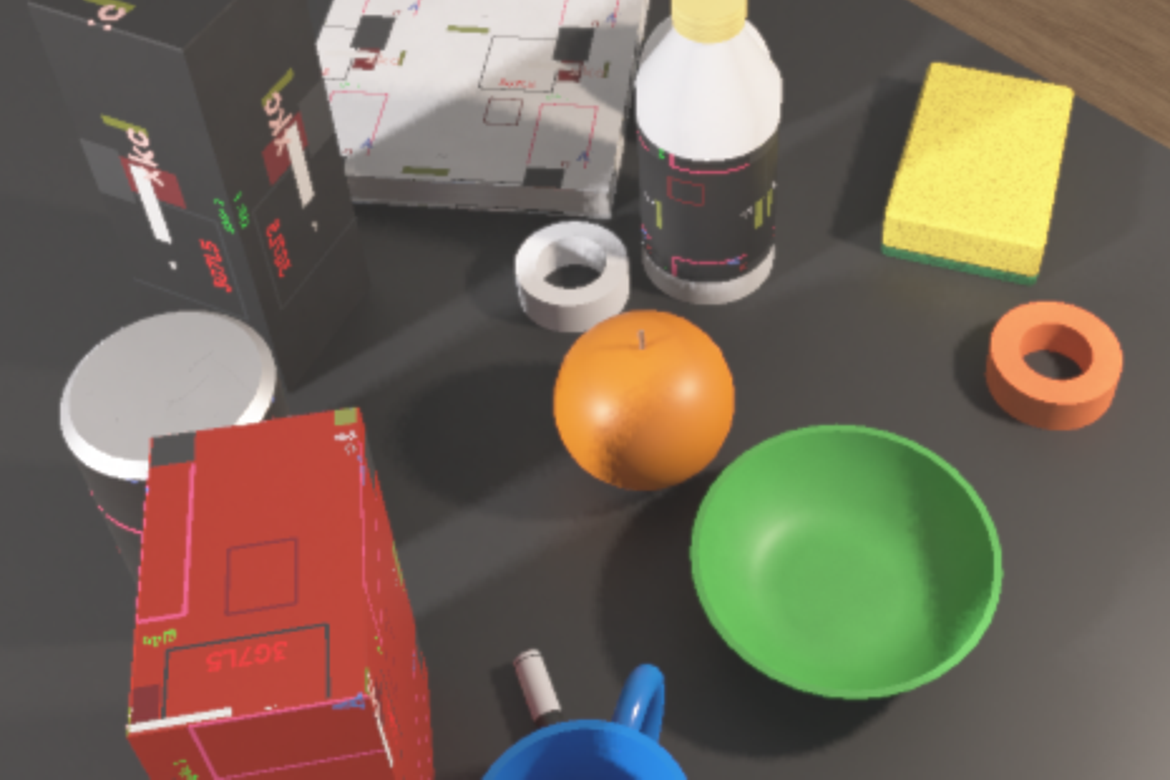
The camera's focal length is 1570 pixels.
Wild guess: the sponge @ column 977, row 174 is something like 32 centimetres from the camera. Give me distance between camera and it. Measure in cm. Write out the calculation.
Physical span ≈ 7.2 cm
Endpoints: (902, 157), (1053, 187)
Apparent span = √((1053 - 902)² + (187 - 157)²) = 154 px
Distance = focal length × physical span / apparent span = 1570 × 7.2 / 154 = 73.4 cm
